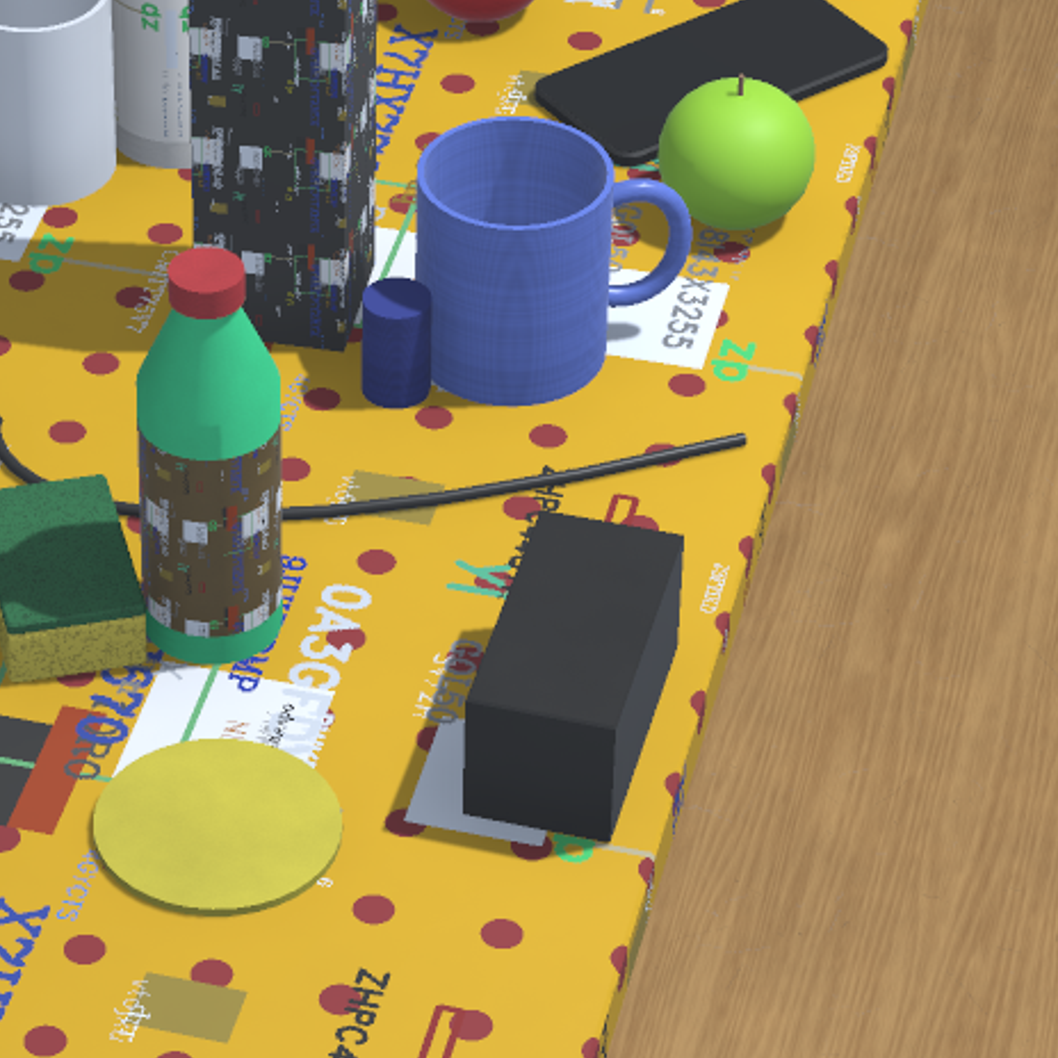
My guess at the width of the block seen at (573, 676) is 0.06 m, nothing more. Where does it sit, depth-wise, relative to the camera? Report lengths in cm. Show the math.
Actual size ≈ 7.3 cm
Opposite edges: (489, 645), (657, 703)
Size in pixels = √((657 - 489)² + (703 - 645)²) = 178 px
Focal length ≈ 4770 px
Depth = focal length × actual size / size in pixels = 4770 × 7.3 / 178 = 195.6 cm
